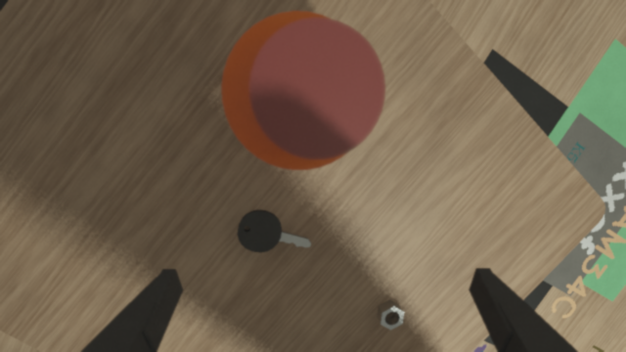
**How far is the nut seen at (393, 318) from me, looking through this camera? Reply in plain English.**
The nut seen at (393, 318) sits 23.6 cm from the camera.

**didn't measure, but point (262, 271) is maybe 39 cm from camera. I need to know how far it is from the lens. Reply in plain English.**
The distance between the lens and point (262, 271) is 21.7 cm.

